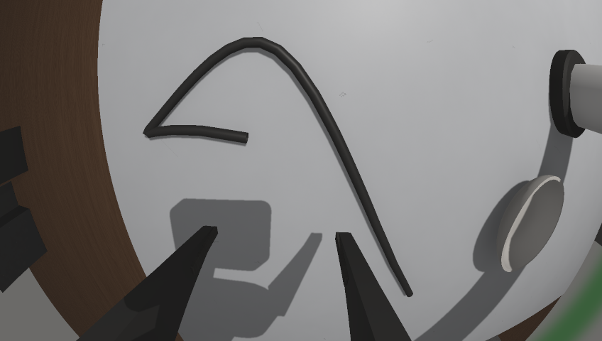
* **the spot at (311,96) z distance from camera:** 12 cm
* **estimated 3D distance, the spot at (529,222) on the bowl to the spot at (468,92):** 17 cm
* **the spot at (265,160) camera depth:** 14 cm
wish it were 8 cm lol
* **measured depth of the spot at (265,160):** 14 cm
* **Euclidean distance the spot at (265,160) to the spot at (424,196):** 11 cm
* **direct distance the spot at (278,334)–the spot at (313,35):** 27 cm
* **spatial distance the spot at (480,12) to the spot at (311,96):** 15 cm
